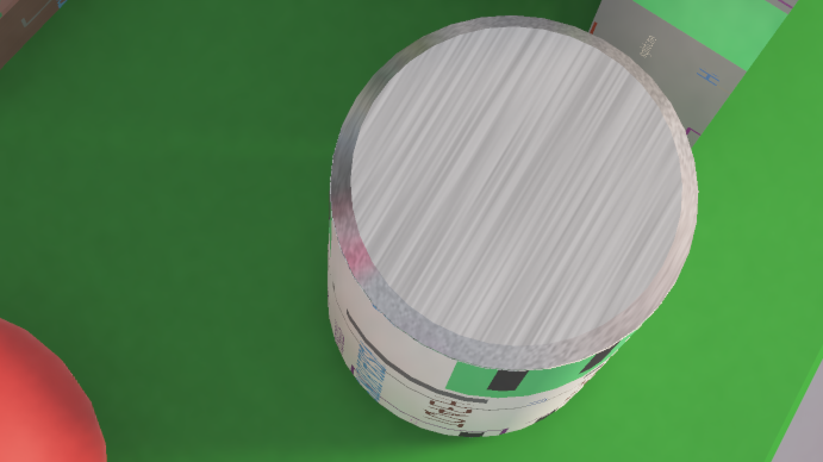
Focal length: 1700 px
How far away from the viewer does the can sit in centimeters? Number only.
33.6
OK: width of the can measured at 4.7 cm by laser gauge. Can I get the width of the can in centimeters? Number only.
4.7
